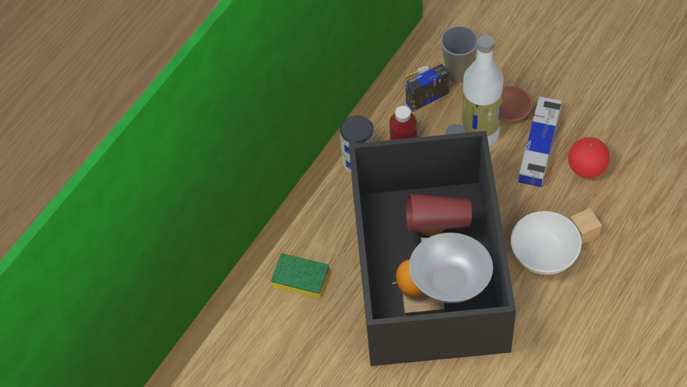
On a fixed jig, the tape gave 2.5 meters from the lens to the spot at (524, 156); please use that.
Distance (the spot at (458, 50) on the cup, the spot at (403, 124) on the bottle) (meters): 0.2
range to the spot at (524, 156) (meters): 2.5
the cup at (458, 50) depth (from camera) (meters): 2.6
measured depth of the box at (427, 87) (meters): 2.6
